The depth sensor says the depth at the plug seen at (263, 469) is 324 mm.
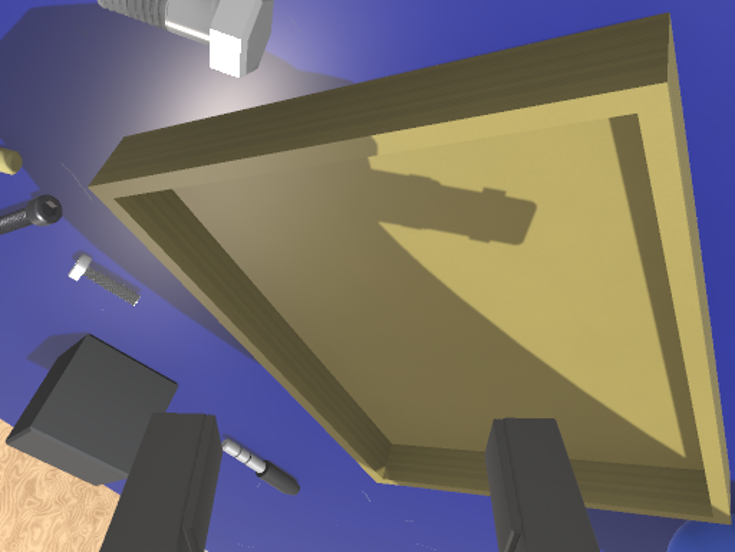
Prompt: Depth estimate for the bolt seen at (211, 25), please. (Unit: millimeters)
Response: 109 mm

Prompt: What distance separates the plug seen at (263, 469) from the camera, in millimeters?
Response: 324 mm

